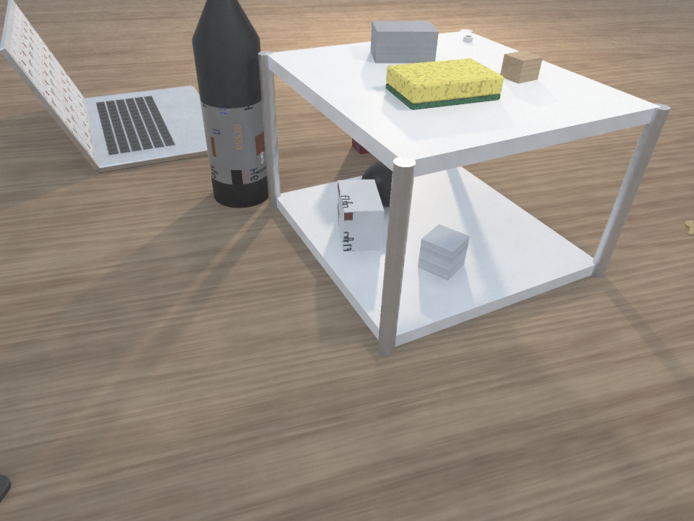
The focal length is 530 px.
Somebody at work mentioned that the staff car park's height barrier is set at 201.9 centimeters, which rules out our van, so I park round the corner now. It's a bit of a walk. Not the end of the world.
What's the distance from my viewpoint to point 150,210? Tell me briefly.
Measured from the camera, point 150,210 is 79.5 centimeters away.
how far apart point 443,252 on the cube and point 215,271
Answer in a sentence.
The vector from point 443,252 on the cube to point 215,271 has a length of 28.8 centimeters.
